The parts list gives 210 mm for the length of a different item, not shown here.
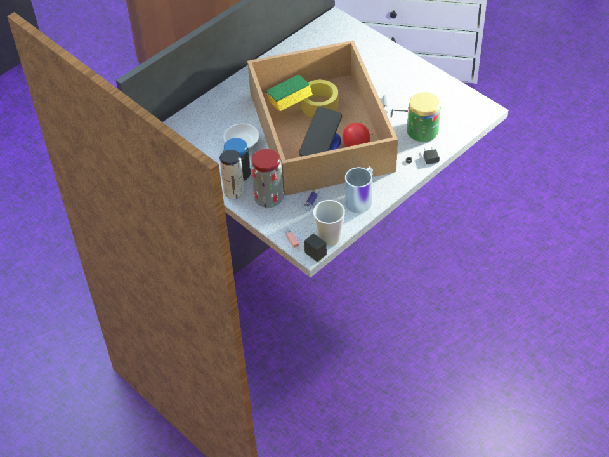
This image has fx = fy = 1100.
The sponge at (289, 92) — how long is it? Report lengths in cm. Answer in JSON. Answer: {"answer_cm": 12}
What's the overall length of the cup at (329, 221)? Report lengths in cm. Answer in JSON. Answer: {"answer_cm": 11}
